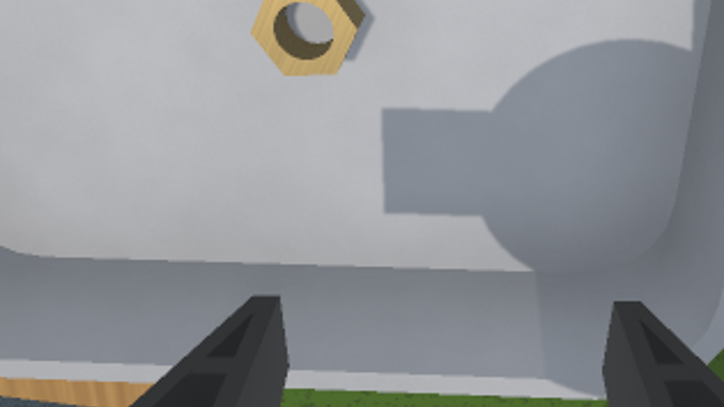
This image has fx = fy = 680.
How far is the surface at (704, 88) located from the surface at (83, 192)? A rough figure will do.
approximately 20 cm
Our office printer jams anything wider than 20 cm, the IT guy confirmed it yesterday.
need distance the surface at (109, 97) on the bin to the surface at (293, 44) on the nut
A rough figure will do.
approximately 7 cm
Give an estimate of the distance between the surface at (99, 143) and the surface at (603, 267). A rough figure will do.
approximately 17 cm
